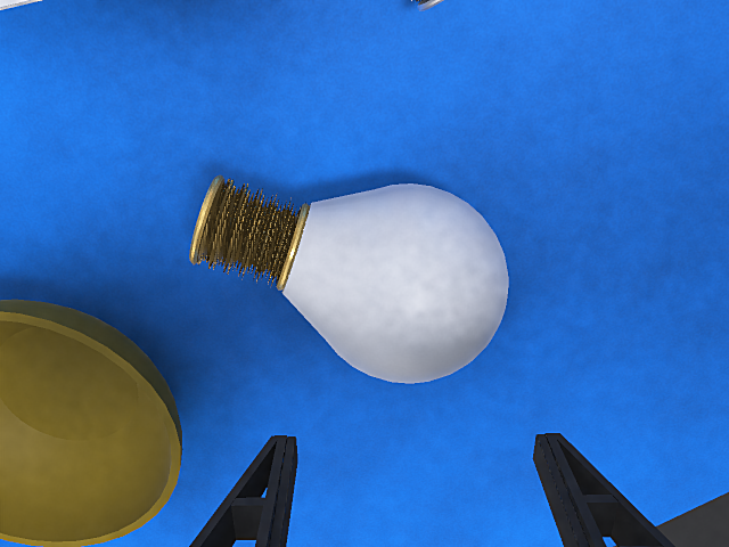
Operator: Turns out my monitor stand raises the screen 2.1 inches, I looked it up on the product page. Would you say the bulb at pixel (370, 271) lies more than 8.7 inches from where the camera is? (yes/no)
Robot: no
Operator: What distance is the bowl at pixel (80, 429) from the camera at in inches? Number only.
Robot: 9
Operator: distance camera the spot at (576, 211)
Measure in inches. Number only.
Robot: 7.7
